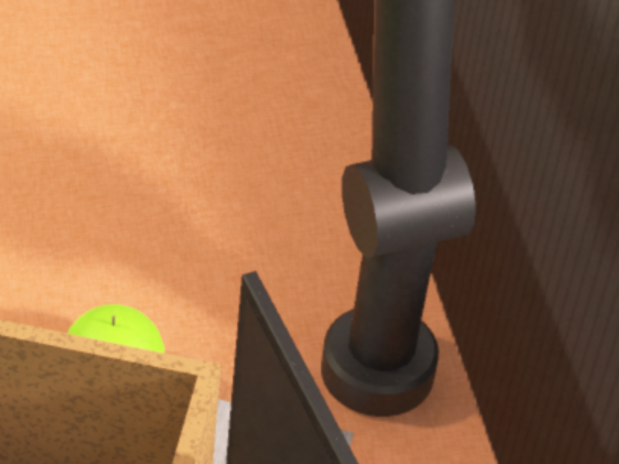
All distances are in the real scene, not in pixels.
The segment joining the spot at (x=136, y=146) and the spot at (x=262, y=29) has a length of 0.6 feet.
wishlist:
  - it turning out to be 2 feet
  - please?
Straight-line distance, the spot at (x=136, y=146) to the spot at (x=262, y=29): 0.6 feet.
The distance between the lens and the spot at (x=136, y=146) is 5.4 feet.
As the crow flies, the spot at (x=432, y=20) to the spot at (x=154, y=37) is 1.7 feet.
